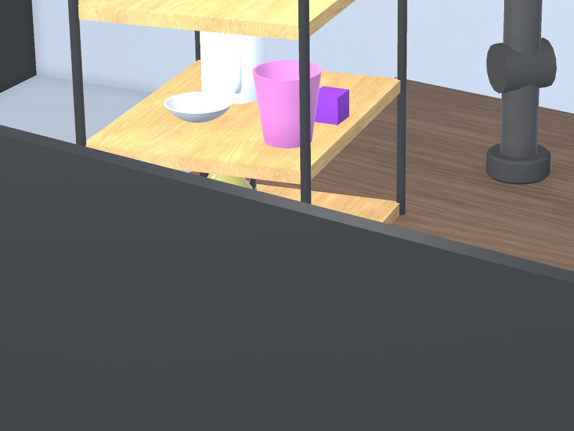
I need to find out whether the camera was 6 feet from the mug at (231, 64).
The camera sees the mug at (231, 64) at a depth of 8 feet.
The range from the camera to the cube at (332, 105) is 8 feet.
